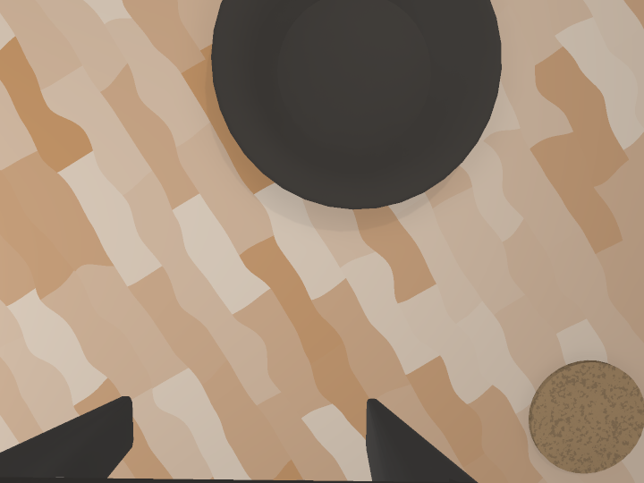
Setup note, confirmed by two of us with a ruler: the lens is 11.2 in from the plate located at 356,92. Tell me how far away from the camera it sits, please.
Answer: 11.2 in.
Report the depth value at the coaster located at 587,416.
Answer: 12.3 in.
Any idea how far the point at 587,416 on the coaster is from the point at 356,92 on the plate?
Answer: 11.8 in.
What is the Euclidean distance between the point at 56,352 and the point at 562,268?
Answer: 14.9 in.
